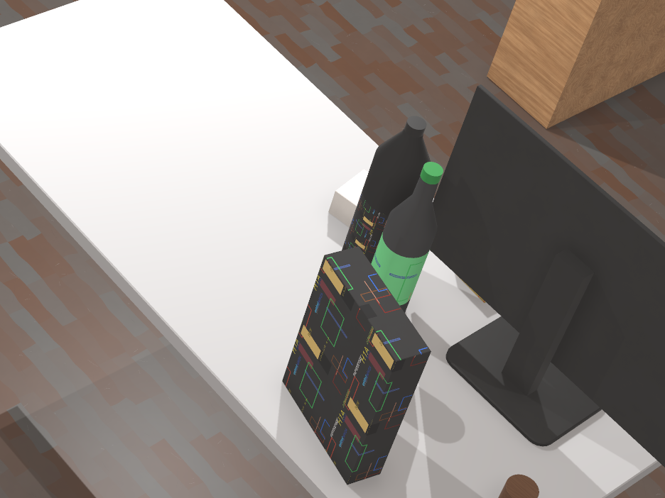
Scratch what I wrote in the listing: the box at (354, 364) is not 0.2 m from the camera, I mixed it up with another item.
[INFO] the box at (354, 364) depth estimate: 2.6 m
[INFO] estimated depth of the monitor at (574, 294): 2.7 m
